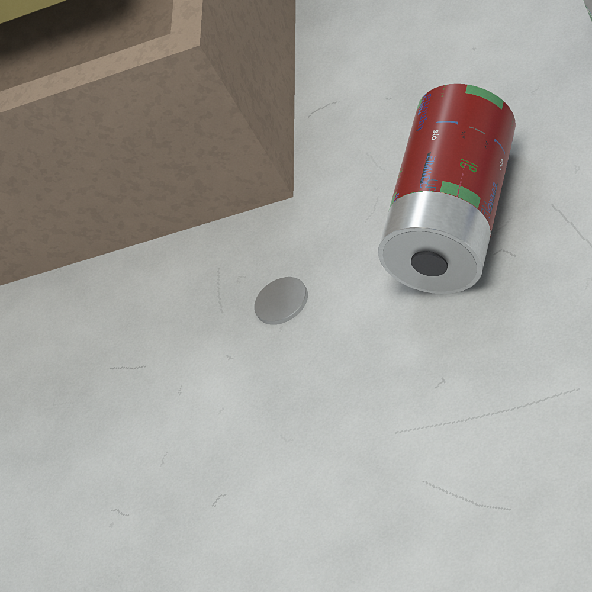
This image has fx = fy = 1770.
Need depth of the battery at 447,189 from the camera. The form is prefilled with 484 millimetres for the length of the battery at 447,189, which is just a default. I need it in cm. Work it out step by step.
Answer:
Real span ≈ 6.8 cm
Opposite edges: (423, 290), (470, 85)
Span in the image = sqrt((470 - 423)^2 + (290 - 85)^2) = 210 px
Depth = focal length * real span / span in the image = 1770 * 6.8 / 210 = 57.3 cm
